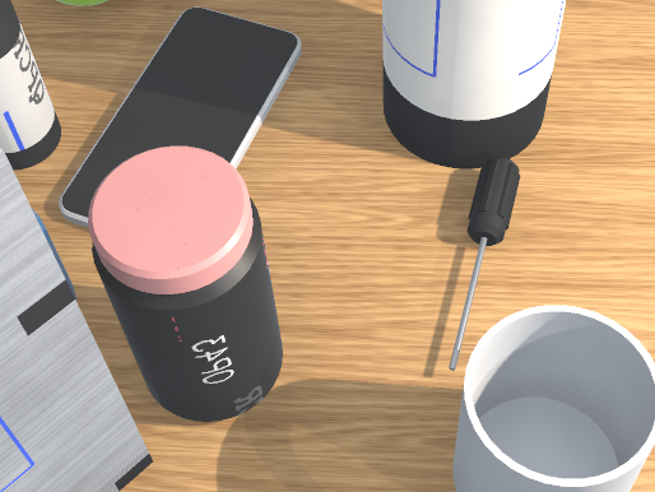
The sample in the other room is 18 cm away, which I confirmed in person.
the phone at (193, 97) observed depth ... 59.8 cm.
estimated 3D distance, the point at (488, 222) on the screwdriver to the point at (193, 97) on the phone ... 18 cm.
